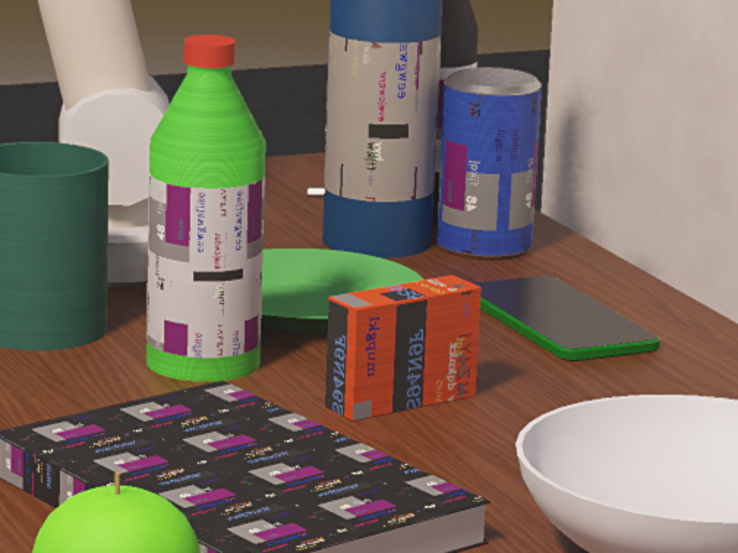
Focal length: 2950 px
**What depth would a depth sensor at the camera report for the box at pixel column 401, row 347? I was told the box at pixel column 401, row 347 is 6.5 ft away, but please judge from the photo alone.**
5.6 ft

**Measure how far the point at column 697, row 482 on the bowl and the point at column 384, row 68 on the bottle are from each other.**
1.6 ft

